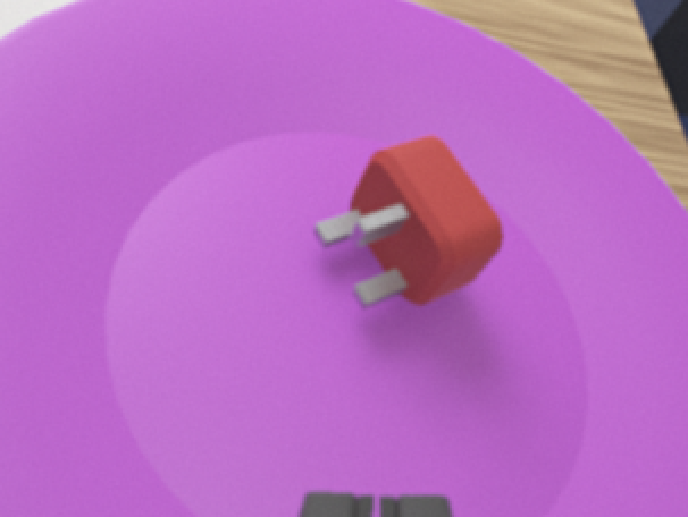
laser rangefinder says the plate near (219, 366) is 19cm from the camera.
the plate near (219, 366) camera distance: 19cm
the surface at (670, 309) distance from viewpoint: 23cm
